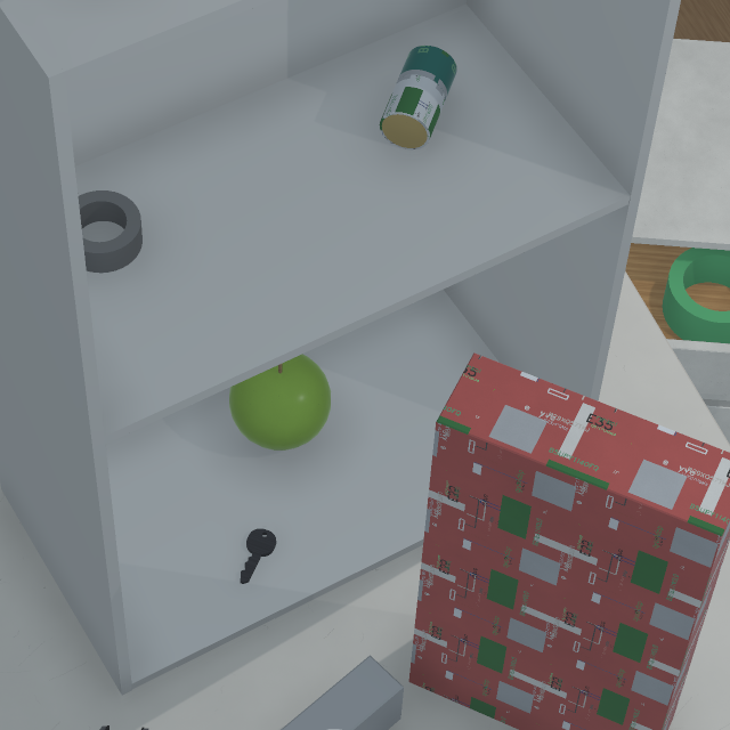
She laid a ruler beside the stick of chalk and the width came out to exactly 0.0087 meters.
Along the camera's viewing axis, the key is 1.58 meters out.
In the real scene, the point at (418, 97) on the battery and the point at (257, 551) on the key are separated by 0.37 meters, point to point.
